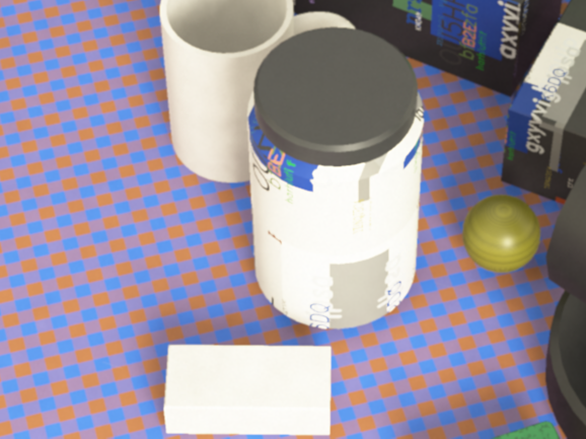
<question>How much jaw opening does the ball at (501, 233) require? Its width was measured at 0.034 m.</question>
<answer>0.034 m</answer>
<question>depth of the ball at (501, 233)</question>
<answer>0.925 m</answer>
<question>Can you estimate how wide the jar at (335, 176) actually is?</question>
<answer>0.07 m</answer>
